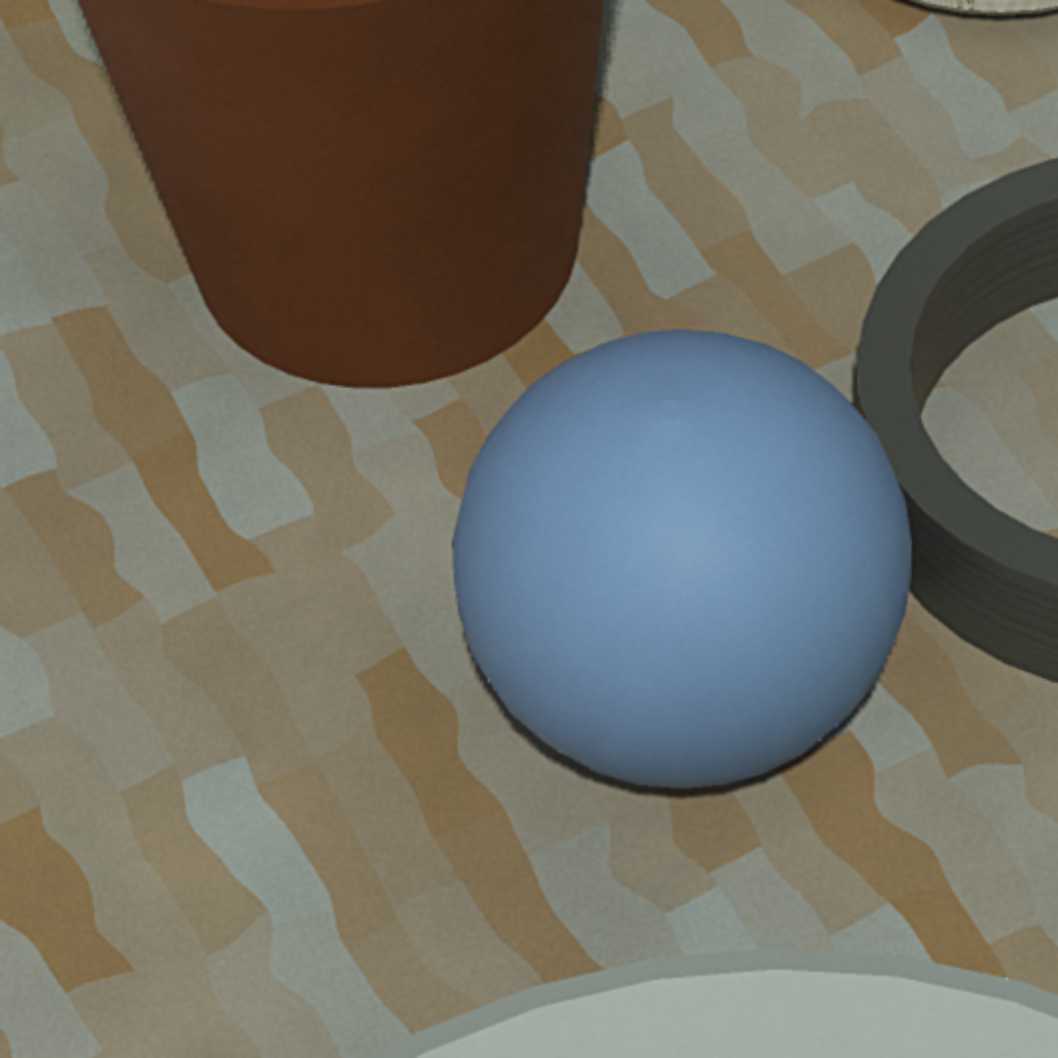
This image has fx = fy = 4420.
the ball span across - 6.5 centimeters
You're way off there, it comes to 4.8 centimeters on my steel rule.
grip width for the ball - 4.8 centimeters
